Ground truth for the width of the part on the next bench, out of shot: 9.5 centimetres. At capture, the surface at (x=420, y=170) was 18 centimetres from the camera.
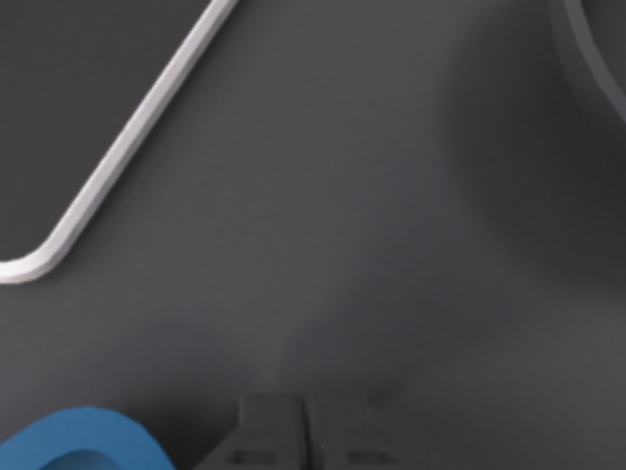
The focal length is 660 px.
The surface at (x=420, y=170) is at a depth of 18 centimetres.
